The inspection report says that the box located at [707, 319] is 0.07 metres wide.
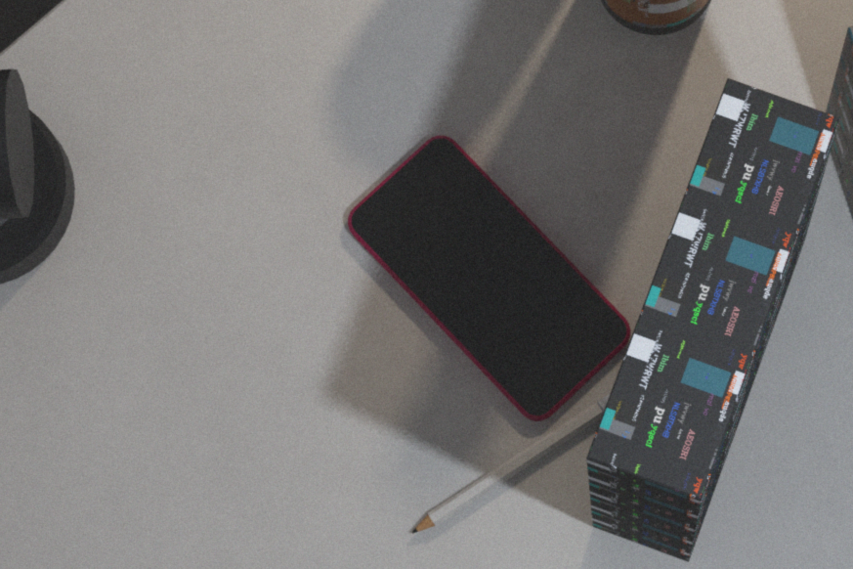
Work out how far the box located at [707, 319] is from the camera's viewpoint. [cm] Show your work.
Real span ≈ 7.0 cm (from the question)
Edge pixels: (646, 297), (767, 341)
Span in pixels = √((767 − 646)² + (341 − 297)²) = 129 px
Focal length ≈ 3100 px
Distance from the camera = focal length × real span / span in pixels = 3100 × 7.0 / 129 = 168.2 cm
